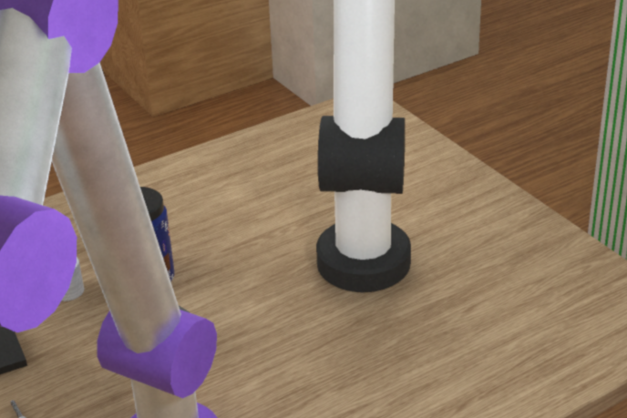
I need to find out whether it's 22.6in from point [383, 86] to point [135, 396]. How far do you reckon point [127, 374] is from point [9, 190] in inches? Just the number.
16.3

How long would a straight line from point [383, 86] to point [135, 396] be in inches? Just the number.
17.5

